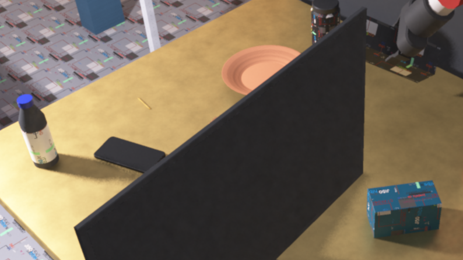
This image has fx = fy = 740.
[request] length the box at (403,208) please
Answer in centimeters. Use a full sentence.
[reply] The true length of the box at (403,208), not its pixel size, is 14 cm.
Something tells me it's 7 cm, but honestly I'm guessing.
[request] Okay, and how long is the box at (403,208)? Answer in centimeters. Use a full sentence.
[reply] The overall length of the box at (403,208) works out to 14 cm.
